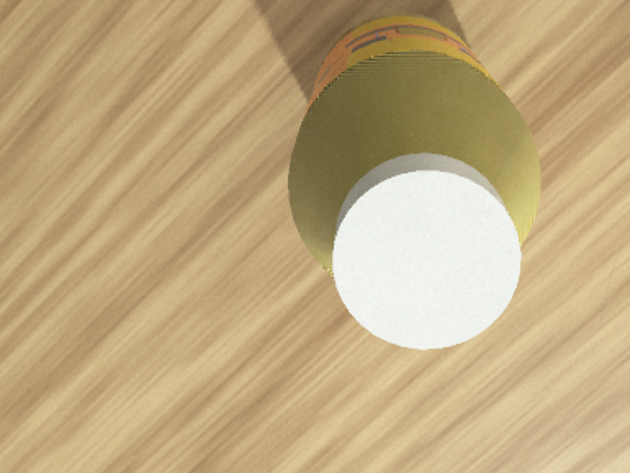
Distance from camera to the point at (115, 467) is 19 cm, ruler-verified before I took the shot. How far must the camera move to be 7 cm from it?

12 cm.

